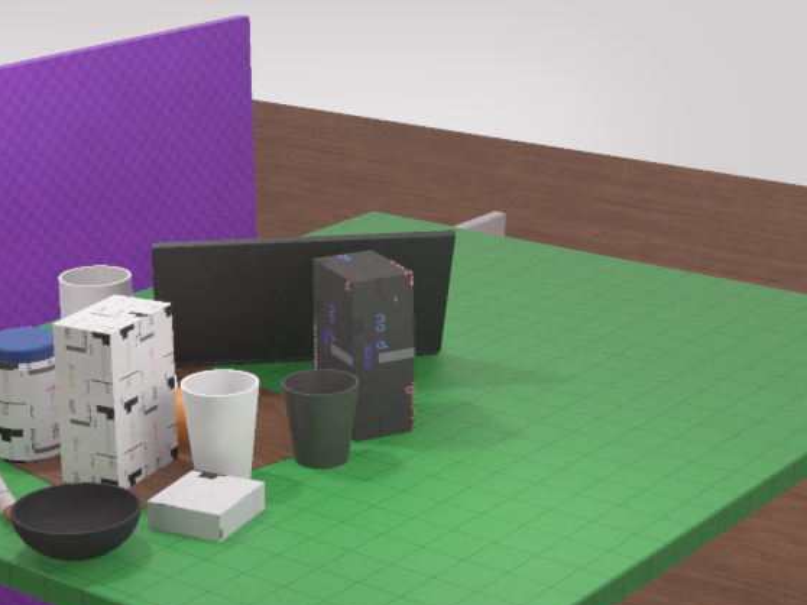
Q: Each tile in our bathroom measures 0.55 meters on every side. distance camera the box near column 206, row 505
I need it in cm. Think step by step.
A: True size ≈ 9.5 cm
Endpoints: (155, 496), (256, 514)
Apparent size = √((256 - 155)² + (514 - 496)²) = 103 px
Focal length ≈ 2020 px
Distance from the camera = focal length × true size / apparent size = 2020 × 9.5 / 103 = 186.3 cm
